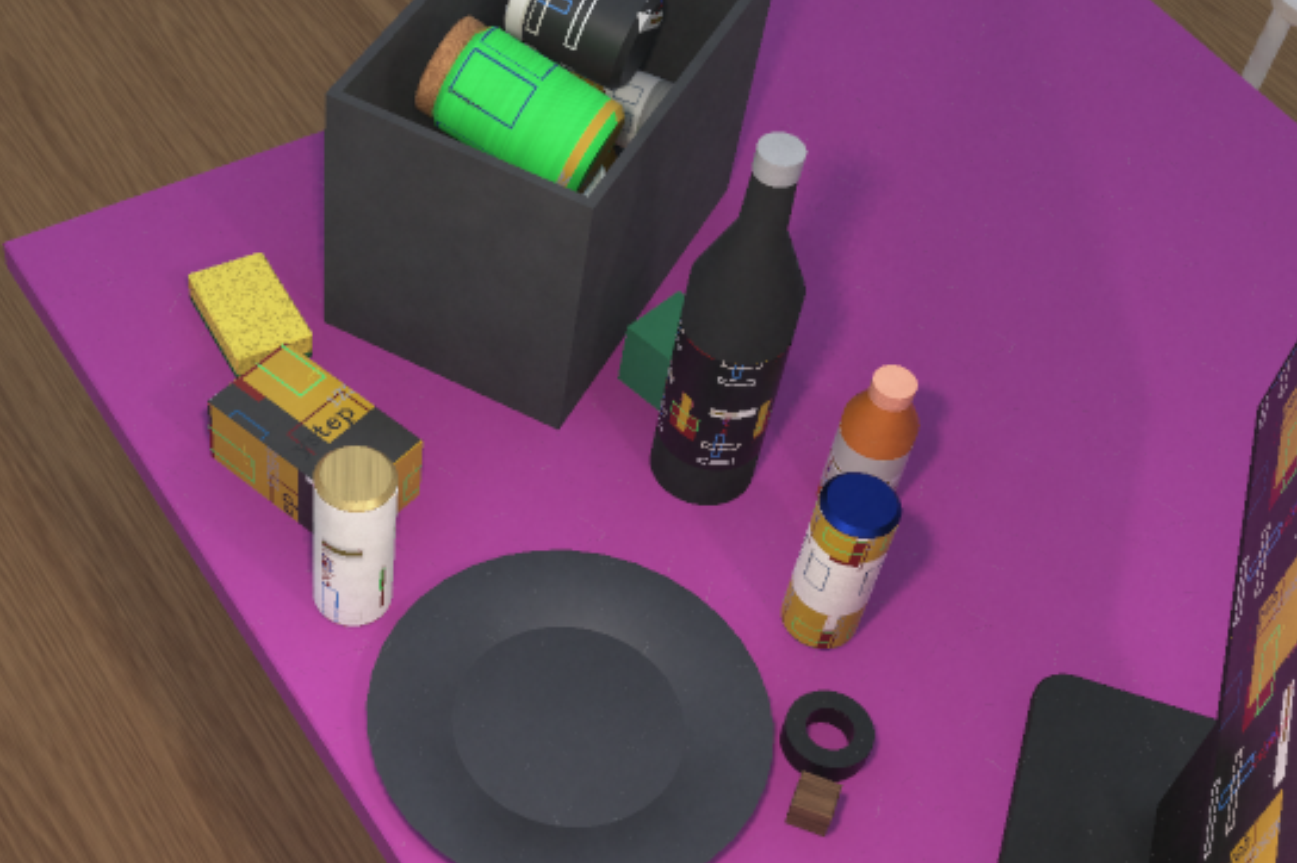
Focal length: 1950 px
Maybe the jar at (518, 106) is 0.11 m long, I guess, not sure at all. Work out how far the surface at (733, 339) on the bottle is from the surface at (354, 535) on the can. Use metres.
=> 0.27 m
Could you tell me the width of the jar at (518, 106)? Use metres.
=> 0.07 m
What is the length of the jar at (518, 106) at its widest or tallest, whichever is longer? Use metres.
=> 0.13 m
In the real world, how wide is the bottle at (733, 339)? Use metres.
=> 0.07 m
